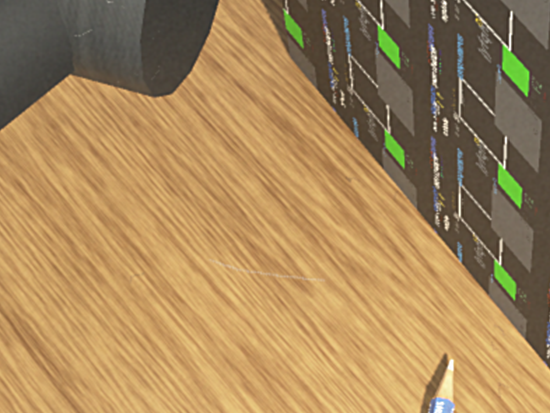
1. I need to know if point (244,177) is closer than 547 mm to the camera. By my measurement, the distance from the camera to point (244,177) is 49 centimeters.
yep
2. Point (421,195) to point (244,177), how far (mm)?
It comes to 52 mm.
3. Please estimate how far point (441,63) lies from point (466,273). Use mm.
It comes to 87 mm.
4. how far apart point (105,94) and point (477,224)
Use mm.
I get 123 mm.
